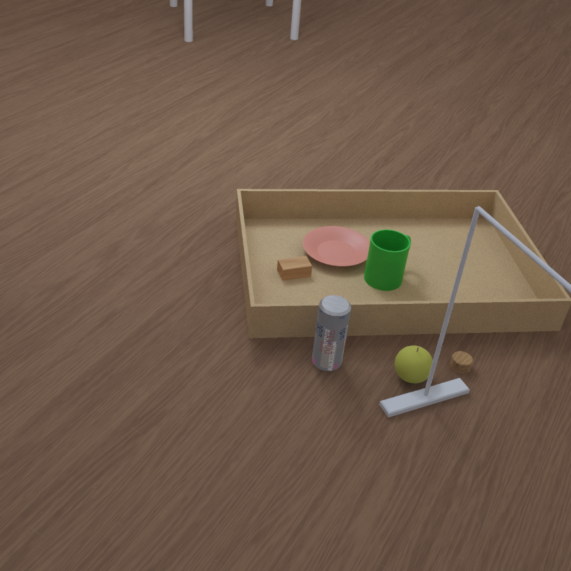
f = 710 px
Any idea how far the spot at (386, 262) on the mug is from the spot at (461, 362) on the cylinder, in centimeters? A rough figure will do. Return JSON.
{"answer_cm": 25}
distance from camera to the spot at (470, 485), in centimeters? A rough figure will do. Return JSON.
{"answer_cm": 107}
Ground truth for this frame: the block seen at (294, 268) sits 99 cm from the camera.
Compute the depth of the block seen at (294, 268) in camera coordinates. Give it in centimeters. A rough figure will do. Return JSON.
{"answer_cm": 99}
